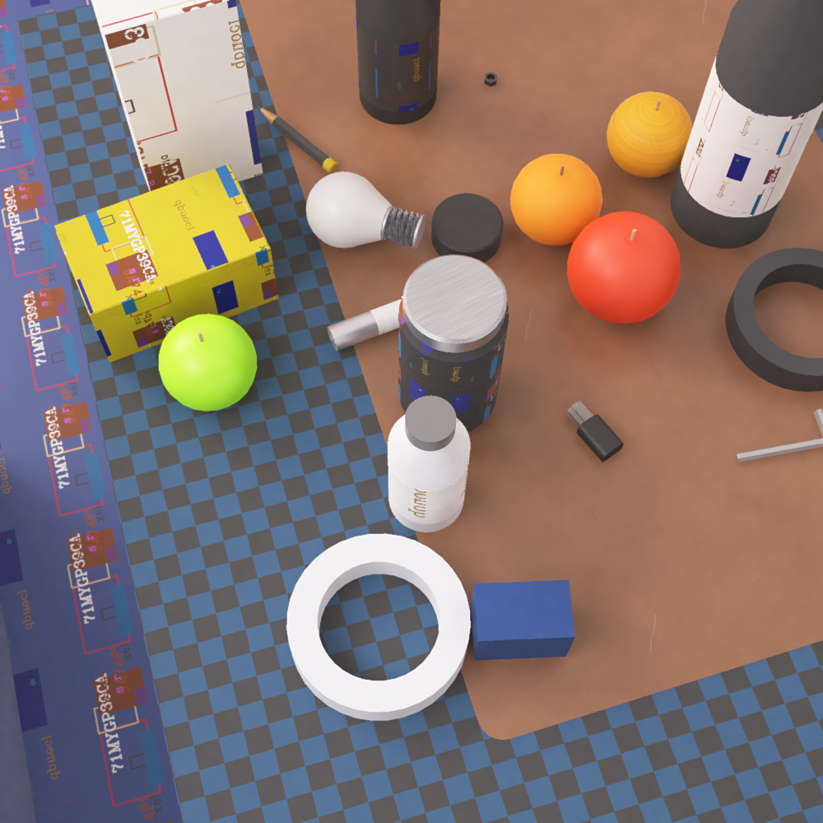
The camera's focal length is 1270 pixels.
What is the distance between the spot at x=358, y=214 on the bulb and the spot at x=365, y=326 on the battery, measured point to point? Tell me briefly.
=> Around 3.1 inches, point to point.
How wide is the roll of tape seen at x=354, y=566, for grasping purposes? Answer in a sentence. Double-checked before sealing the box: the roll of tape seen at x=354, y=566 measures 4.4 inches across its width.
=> That's given as 4.4 inches.
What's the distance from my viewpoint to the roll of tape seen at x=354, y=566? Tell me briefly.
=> 31.4 inches from the camera.
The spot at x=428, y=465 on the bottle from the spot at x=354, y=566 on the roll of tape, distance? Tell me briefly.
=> 3.7 inches
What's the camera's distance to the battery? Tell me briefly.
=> Depth: 34.7 inches.
